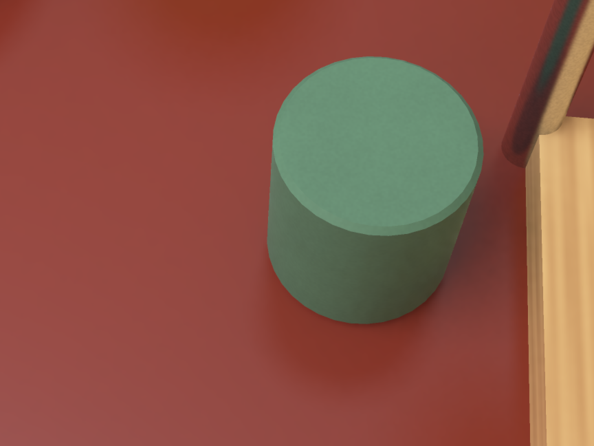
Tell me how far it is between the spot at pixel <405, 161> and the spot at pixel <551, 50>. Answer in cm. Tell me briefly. approx 3.9cm
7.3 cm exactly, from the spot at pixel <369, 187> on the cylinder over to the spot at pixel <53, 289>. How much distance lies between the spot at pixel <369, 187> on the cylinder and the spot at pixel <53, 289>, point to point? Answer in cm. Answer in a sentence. No need to estimate: it's 7.3cm.
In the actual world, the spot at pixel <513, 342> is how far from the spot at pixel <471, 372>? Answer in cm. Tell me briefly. Straight line: 1.1cm.
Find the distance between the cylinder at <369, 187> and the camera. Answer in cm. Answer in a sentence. The depth is 21.4cm.
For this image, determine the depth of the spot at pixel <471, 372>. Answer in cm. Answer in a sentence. That's 24.2cm.
